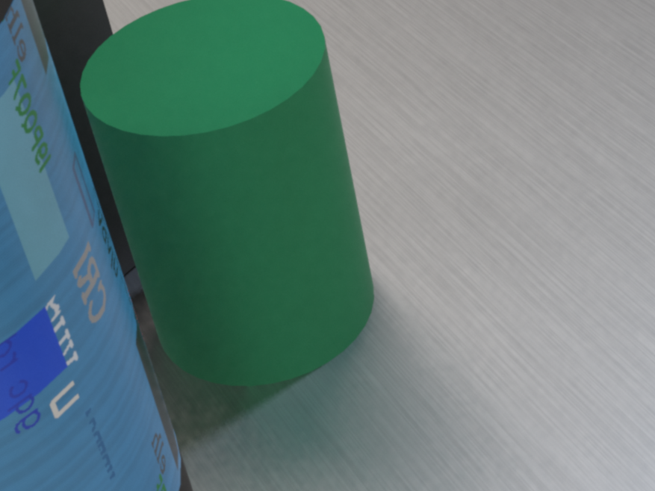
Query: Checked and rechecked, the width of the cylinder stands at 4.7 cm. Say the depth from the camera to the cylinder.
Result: 29.2 cm.
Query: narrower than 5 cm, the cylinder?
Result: Yes.
